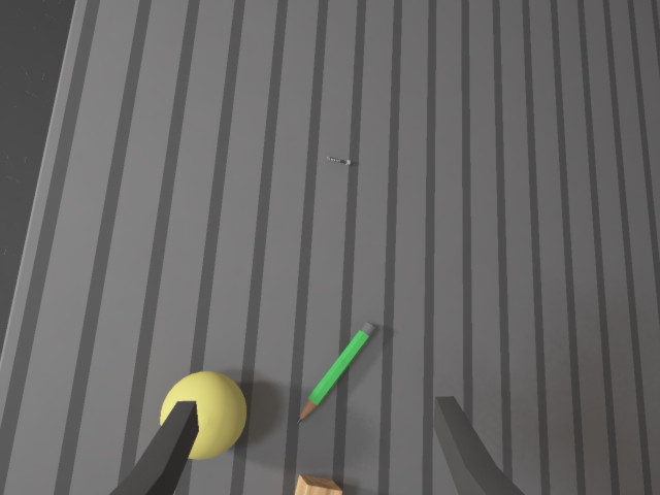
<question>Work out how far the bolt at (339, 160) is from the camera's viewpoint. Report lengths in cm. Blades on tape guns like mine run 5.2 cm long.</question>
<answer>about 40 cm</answer>
